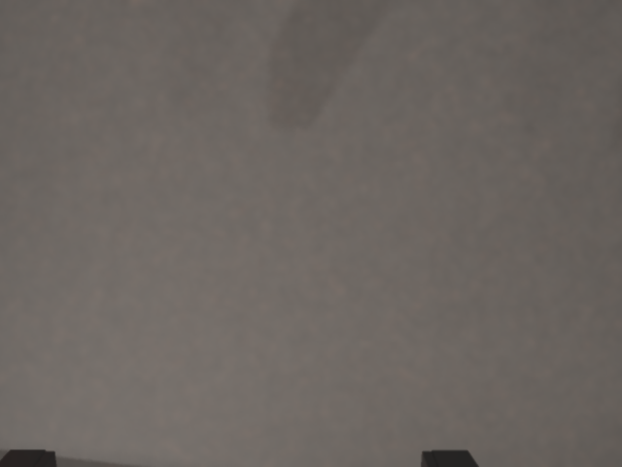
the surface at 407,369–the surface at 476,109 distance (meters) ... 0.076
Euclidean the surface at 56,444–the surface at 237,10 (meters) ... 0.144
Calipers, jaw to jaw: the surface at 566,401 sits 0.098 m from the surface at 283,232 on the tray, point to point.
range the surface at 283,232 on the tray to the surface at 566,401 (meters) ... 0.098
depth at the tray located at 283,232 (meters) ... 0.142
